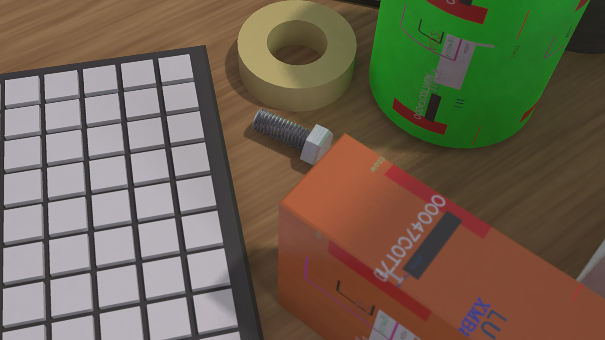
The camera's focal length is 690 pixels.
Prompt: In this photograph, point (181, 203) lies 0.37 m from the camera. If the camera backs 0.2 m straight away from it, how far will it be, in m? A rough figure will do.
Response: 0.57 m

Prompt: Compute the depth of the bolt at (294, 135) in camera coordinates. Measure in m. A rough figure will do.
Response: 0.4 m

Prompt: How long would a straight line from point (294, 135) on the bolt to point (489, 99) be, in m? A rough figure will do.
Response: 0.11 m

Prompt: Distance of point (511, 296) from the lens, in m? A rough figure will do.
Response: 0.25 m

